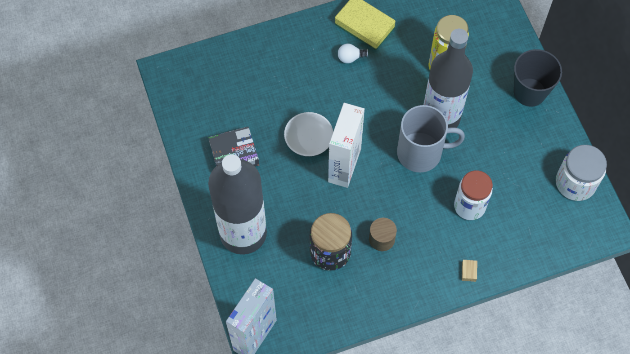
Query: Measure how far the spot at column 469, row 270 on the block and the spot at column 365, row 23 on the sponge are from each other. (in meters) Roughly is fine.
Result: 0.5
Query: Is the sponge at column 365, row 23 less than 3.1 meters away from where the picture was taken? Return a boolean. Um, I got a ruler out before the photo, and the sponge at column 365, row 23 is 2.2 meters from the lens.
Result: True.
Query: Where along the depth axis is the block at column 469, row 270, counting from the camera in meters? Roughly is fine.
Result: 2
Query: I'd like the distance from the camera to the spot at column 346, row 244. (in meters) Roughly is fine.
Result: 1.9
